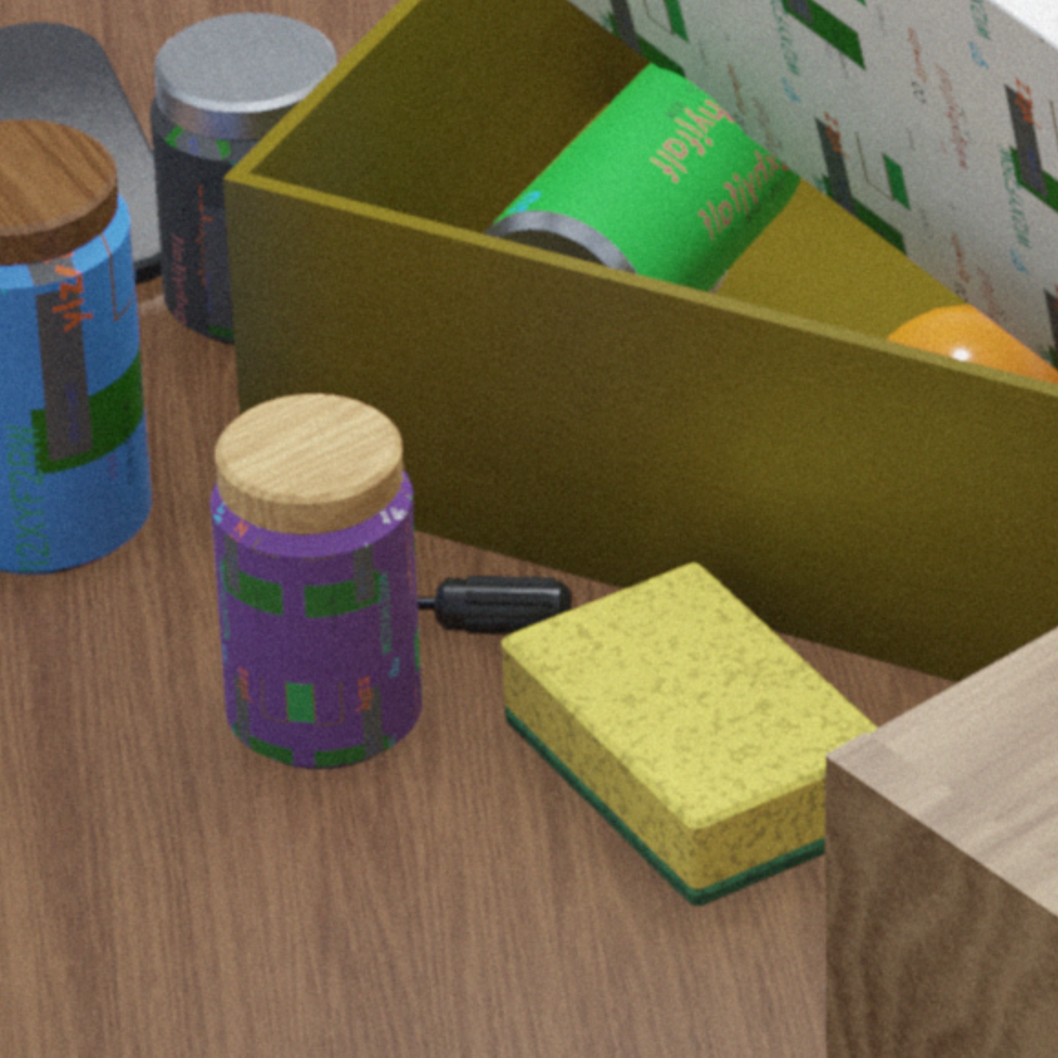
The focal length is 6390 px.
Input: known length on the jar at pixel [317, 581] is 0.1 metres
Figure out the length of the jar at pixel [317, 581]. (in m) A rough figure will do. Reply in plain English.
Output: Based on your figure, 0.1 metres.
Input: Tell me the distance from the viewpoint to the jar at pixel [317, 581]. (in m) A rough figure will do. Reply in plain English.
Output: The depth is 1.7 metres.
